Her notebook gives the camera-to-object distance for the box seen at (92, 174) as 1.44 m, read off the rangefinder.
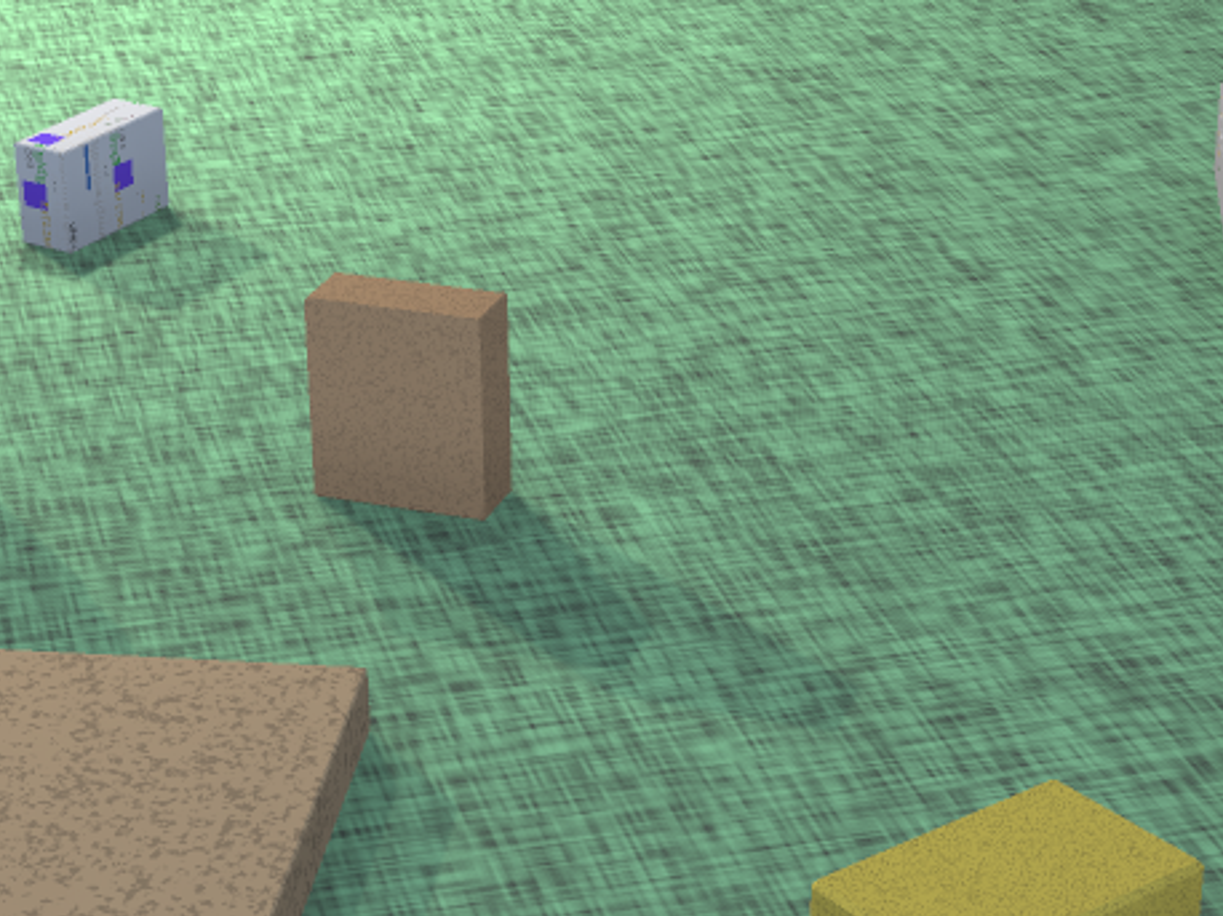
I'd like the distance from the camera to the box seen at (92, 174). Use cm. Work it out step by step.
Depth ≈ 144.0 cm (as stated)
No estimate is needed, so the answer is 144.0 cm.
